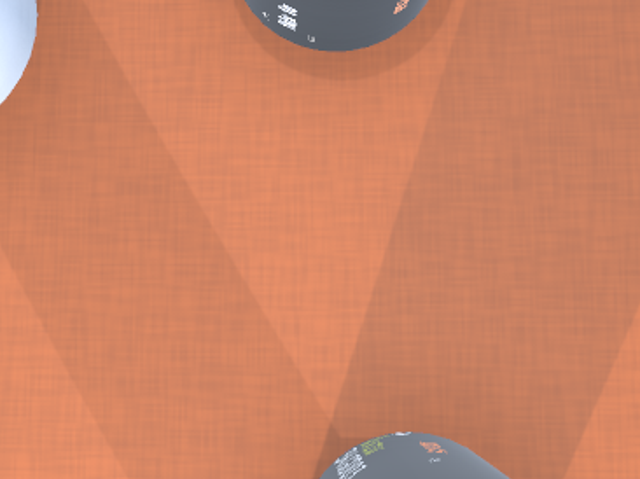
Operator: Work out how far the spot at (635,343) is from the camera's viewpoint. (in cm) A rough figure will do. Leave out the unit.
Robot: 31
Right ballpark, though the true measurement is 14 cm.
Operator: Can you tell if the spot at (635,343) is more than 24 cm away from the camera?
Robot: No
